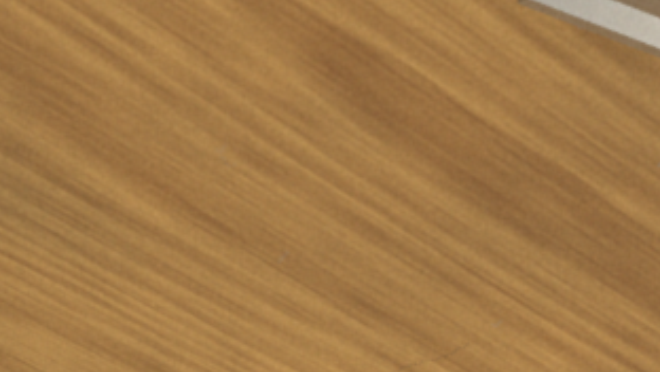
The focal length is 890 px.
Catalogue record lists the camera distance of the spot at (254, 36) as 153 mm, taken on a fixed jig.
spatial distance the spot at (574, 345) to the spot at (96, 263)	99 mm.
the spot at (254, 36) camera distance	153 mm.
